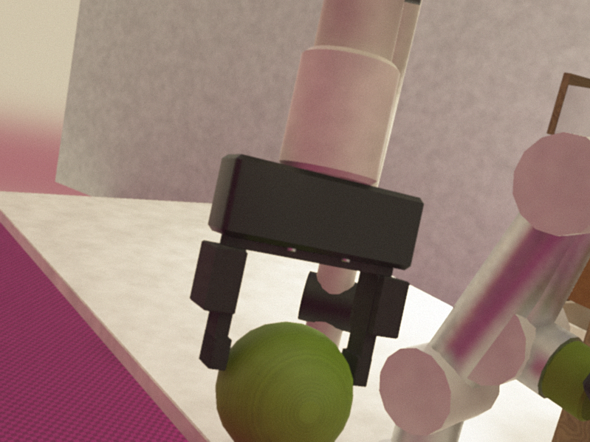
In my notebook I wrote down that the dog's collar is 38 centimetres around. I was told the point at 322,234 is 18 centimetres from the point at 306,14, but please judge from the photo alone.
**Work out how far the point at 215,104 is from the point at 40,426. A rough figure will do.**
274 centimetres

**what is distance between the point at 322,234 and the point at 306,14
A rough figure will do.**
393 centimetres

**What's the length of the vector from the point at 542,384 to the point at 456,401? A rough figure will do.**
9 centimetres

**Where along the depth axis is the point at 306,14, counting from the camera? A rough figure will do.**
412 centimetres

